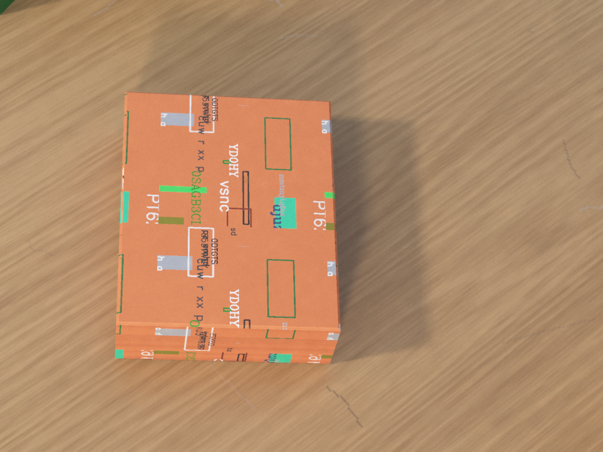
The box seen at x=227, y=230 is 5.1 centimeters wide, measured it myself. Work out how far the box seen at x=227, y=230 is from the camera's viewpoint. Approximately 35.1 centimeters
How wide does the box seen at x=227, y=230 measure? 5.1 centimeters
